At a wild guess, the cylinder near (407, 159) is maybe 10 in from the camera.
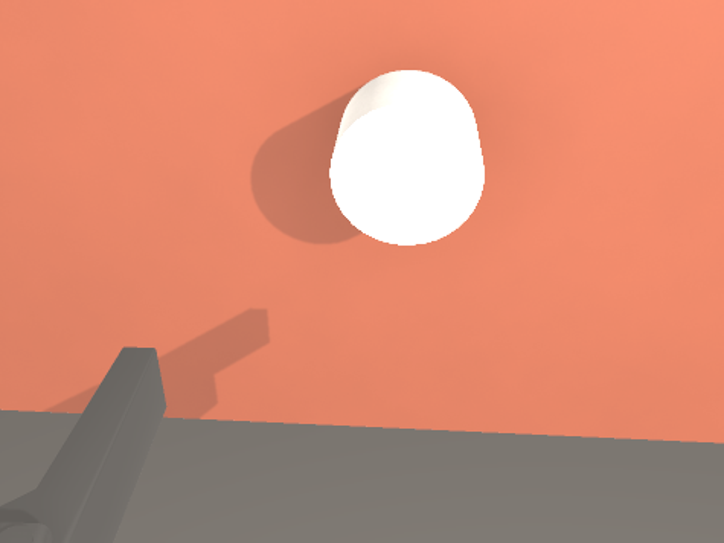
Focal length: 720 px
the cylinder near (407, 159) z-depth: 8 in
